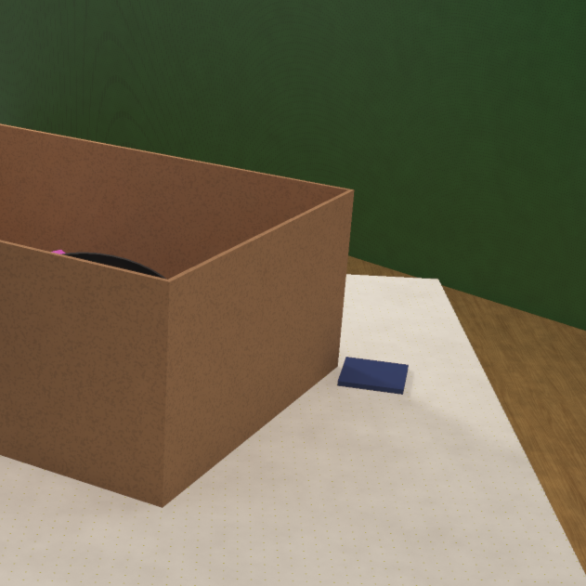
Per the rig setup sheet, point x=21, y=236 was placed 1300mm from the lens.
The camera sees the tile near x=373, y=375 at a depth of 1139mm.
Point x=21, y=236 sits 1300mm from the camera.
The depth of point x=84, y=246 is 1264mm.
